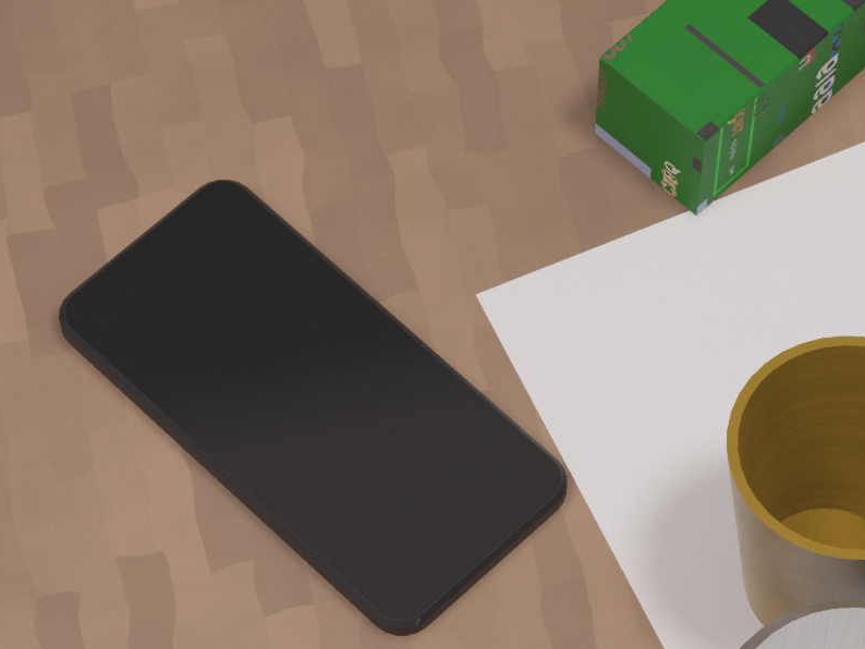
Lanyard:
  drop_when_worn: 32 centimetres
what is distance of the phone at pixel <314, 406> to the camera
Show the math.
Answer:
Actual size ≈ 7.3 cm
Edges: (230, 492), (392, 315)
Apparent size = √((392 − 230)² + (492 − 315)²) = 240 px
Focal length ≈ 3720 px
Depth = focal length × actual size / apparent size = 3720 × 7.3 / 240 = 113.2 cm
